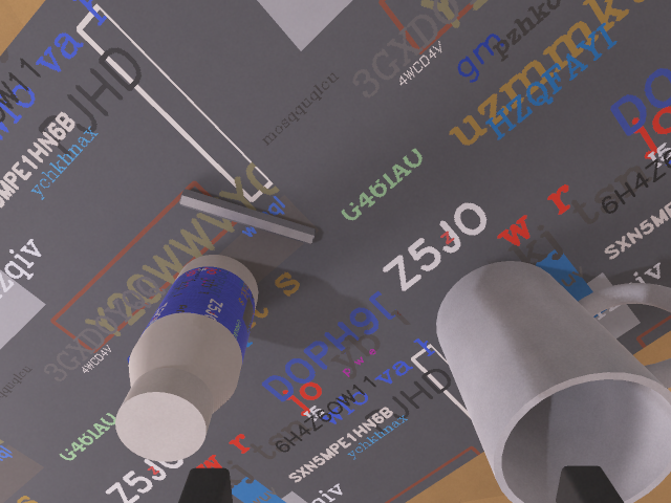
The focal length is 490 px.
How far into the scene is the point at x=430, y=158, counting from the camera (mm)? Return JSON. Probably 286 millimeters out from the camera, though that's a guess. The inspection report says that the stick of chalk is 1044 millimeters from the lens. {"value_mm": 232}
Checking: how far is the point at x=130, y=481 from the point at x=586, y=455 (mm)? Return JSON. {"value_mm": 261}
